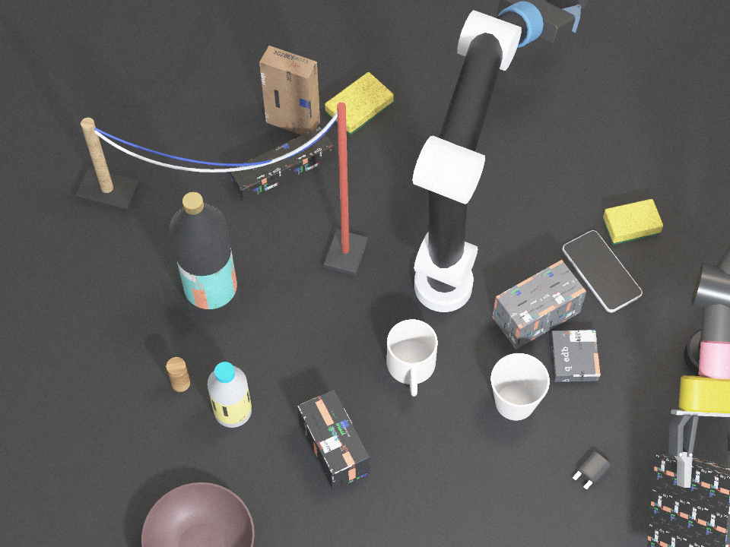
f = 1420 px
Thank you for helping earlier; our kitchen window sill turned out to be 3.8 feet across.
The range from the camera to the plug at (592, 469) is 7.3 feet.
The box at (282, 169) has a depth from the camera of 8.1 feet.
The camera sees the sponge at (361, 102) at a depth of 8.4 feet.
